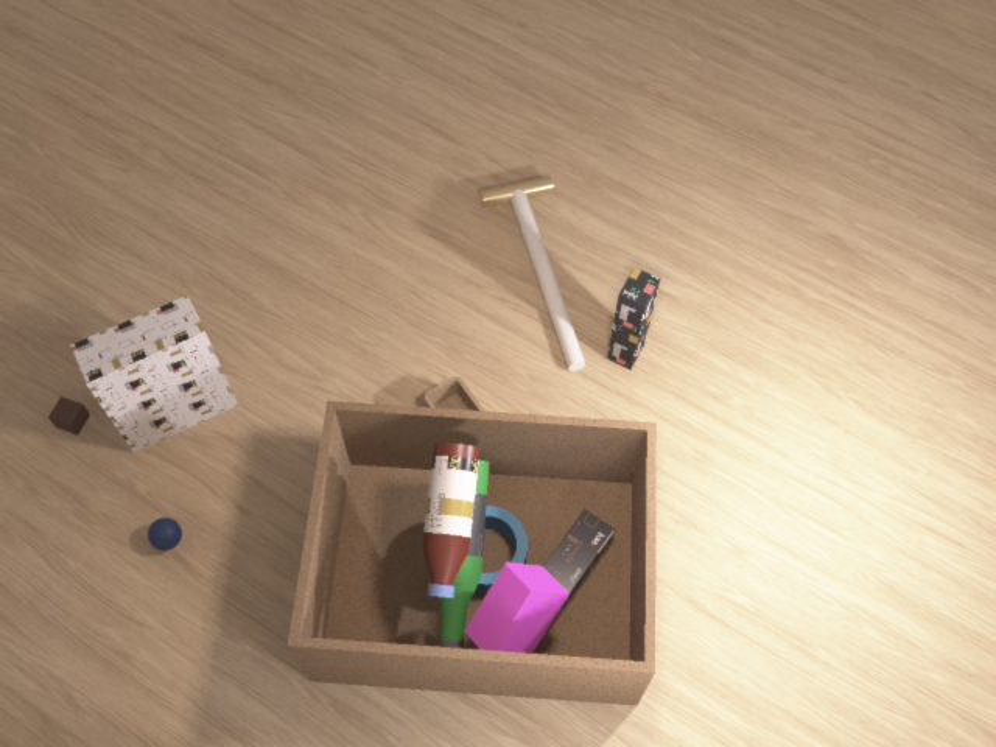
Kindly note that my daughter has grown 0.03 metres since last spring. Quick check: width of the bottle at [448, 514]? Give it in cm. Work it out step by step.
Distance from the camera ≈ 128.1 cm
Edges: (425, 517), (470, 522)
Apparent span = √((470 − 425)² + (522 − 517)²) = 45 px
Focal length ≈ 1110 px
True span = distance from the camera × apparent span / focal length = 128.1 × 45 / 1110 = 5.2 cm
